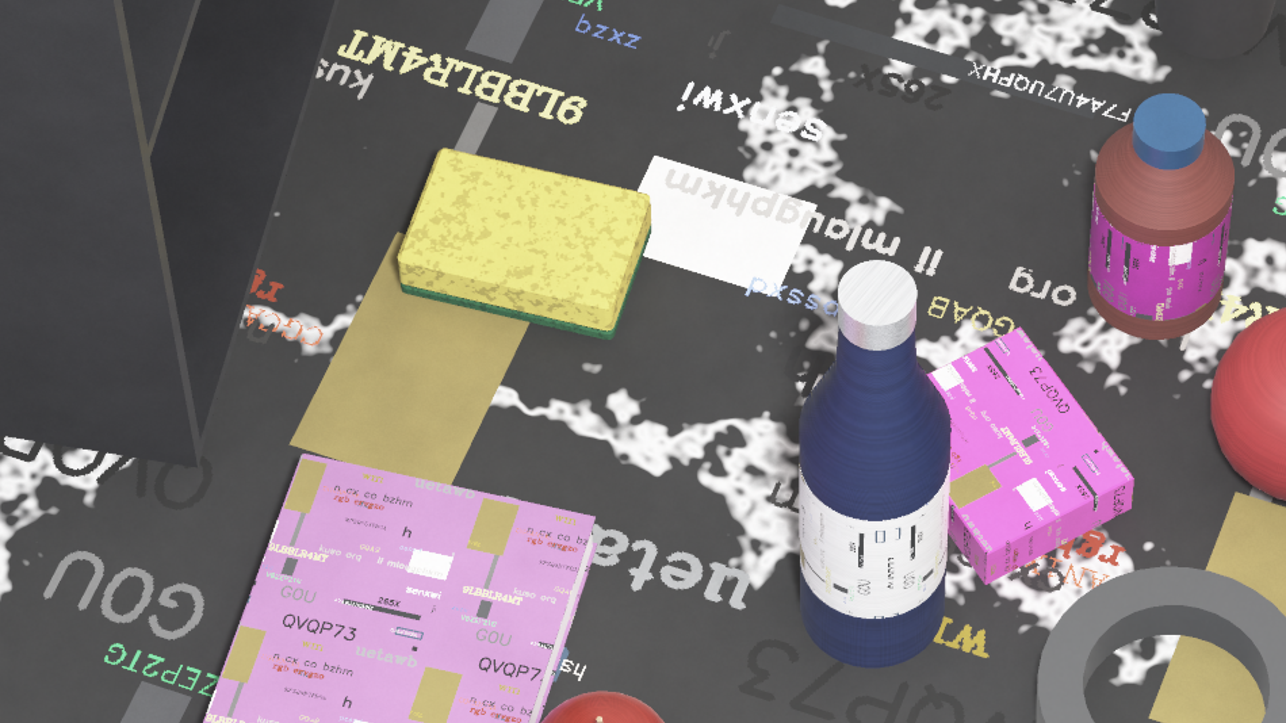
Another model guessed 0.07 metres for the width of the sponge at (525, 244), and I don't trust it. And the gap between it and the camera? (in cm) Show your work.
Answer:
Actual span: about 6.6 cm
Endpoints: (508, 315), (541, 170)
Apparent span = sqrt((541 - 508)^2 + (315 - 170)^2) = 149 px
Focal length: about 5320 px
Distance from the camera = focal length * actual span / apparent span = 5320 * 6.6 / 149 = 235.7 cm
